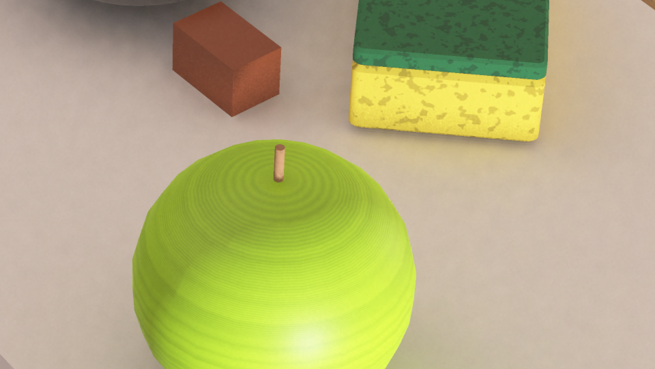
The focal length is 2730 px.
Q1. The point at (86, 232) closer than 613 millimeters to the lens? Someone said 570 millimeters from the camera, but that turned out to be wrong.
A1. No.

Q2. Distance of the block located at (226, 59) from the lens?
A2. 790 millimeters.

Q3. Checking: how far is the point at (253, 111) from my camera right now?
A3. 800 millimeters.

